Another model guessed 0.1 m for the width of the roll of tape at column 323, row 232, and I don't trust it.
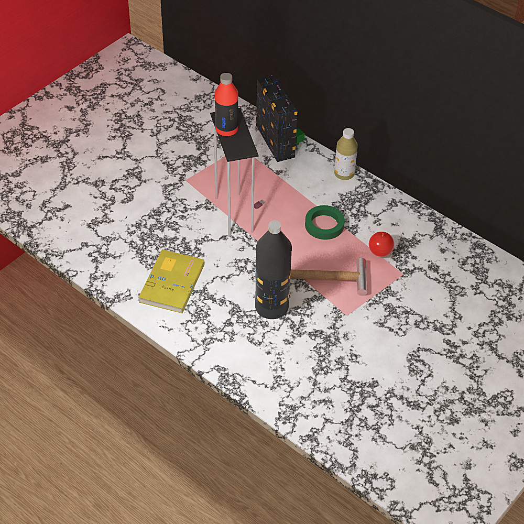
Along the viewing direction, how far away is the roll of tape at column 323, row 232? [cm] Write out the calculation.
Real size ~ 10.6 cm
Opposite edges: (305, 220), (343, 224)
Apparent size = sqrt((343 - 305)**2 + (224 - 220)**2) = 38 px
Focal length ~ 1100 px
Distance from the camera = focal length * real size / apparent size = 1100 * 10.6 / 38 = 306.8 cm
